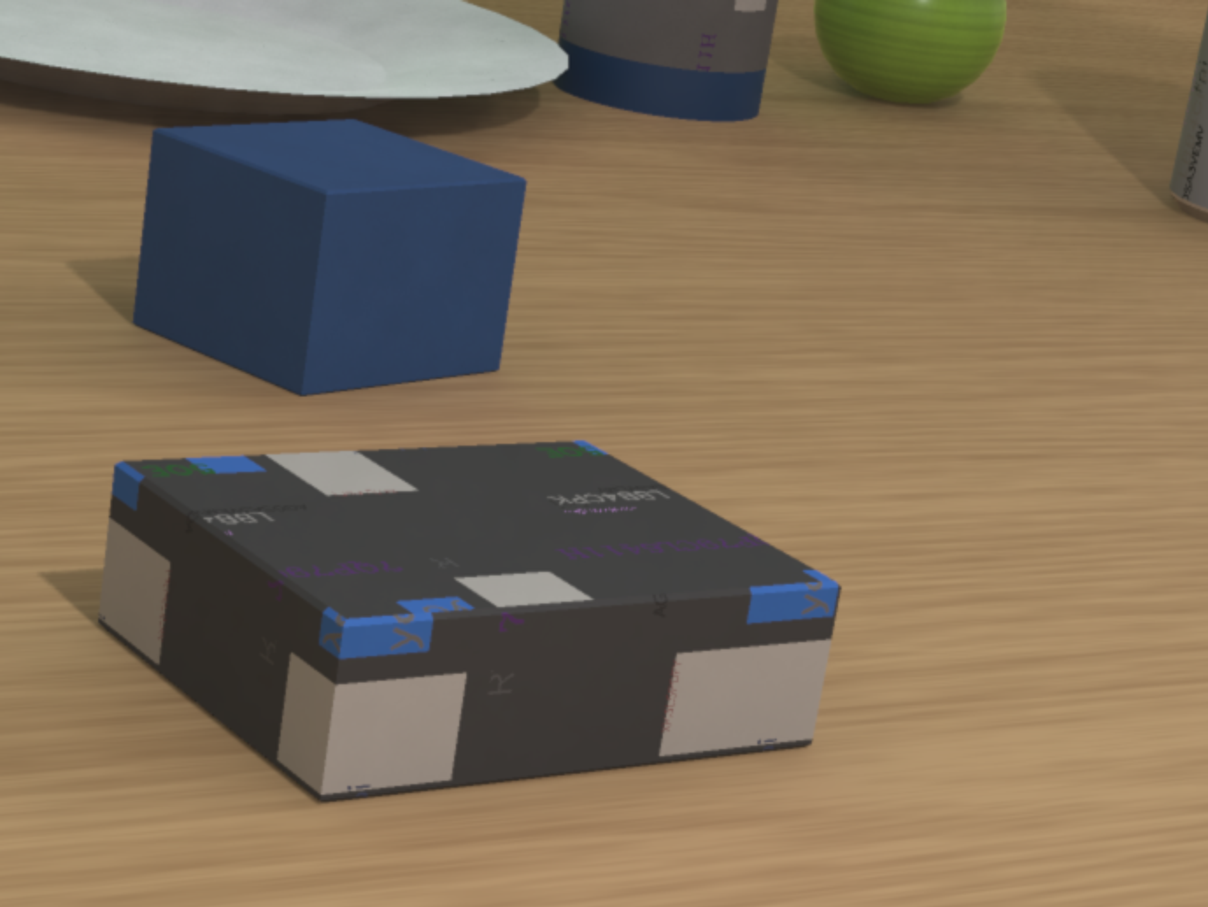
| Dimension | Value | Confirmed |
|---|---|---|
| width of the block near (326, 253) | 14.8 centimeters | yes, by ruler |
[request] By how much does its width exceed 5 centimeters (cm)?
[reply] 9.8 centimeters.
